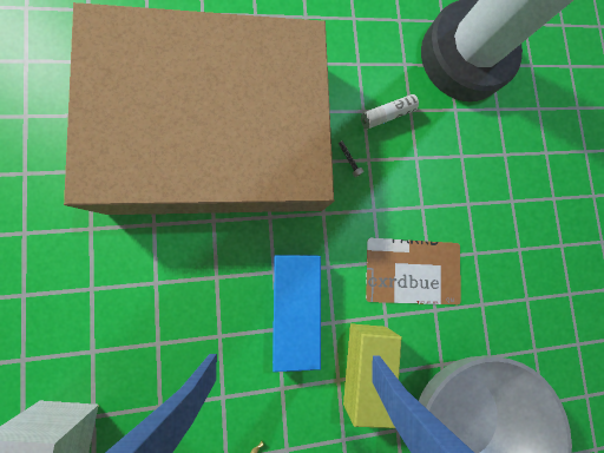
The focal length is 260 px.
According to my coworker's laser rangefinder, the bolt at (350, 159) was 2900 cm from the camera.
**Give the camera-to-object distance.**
It looks closer to 22.3 cm, so I'd double-check that 2900 cm.

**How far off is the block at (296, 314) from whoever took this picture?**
19.4 cm

